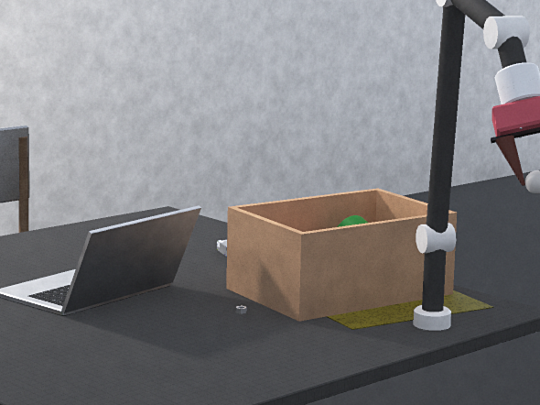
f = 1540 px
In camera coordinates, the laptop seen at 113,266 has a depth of 2.95 m.
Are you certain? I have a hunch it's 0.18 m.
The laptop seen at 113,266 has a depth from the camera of 2.95 m.
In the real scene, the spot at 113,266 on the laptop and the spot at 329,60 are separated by 4.13 m, point to point.
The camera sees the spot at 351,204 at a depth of 3.25 m.
